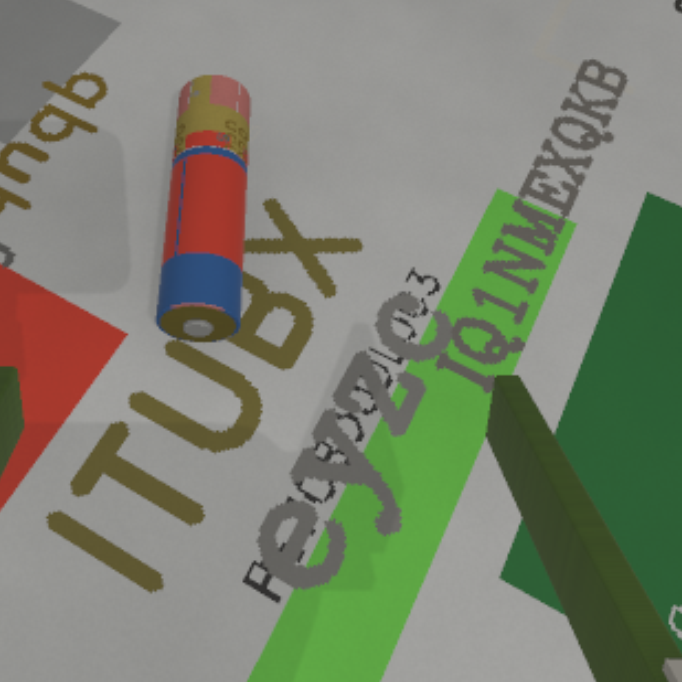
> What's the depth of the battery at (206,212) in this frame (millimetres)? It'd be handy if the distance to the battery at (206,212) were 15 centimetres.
171
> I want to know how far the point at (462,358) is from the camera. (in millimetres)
185
